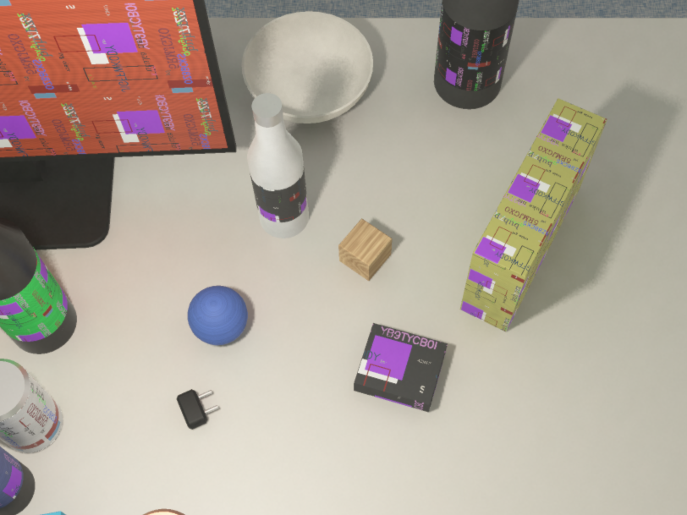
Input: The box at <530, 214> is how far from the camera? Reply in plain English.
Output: That's 99.2 centimetres.
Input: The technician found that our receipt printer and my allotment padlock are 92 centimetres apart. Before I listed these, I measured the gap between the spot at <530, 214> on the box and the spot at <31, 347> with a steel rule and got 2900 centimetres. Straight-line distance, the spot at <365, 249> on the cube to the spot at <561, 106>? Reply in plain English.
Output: approx 27 centimetres
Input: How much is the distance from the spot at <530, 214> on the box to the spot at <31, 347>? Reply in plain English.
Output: Roughly 56.6 centimetres. The 2900 centimetres figure must have the wrong number or unit.
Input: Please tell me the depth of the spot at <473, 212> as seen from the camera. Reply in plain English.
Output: The depth is 116.5 centimetres.
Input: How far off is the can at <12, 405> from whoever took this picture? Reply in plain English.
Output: About 94.2 centimetres.
